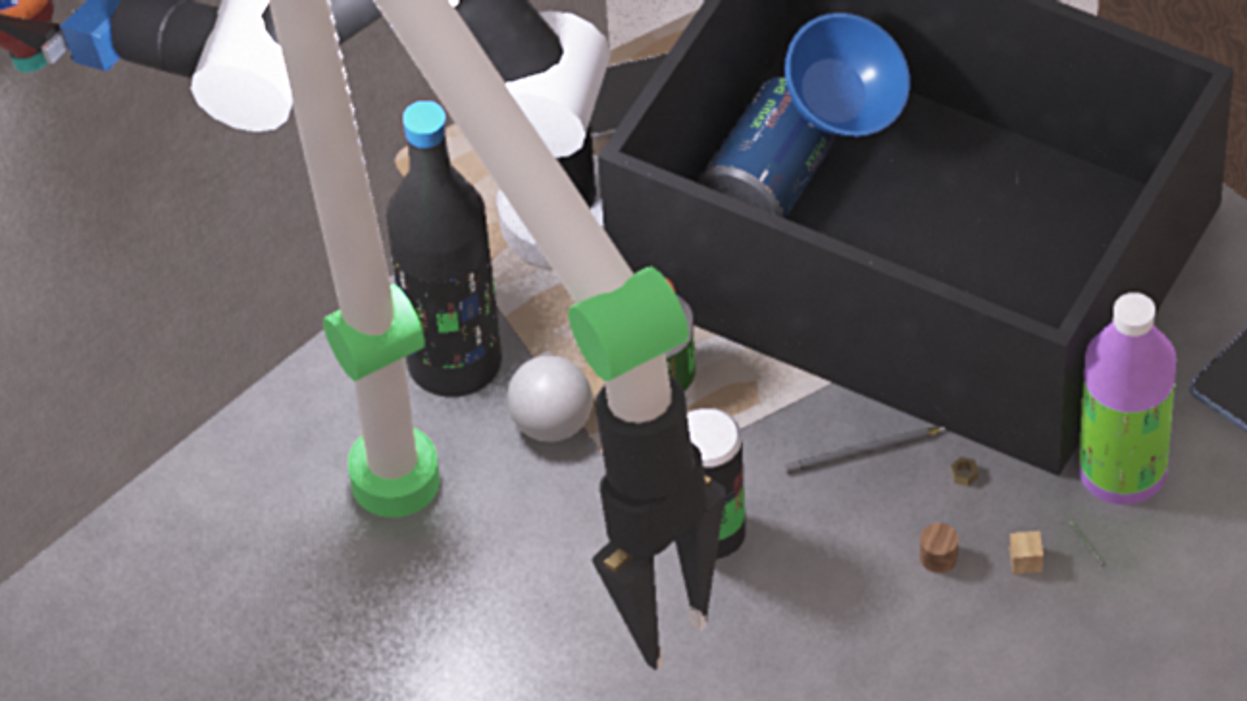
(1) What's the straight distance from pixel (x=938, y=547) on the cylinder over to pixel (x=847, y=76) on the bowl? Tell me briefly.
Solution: 0.43 m or so.
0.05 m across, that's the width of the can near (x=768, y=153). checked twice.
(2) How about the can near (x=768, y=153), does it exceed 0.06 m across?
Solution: No
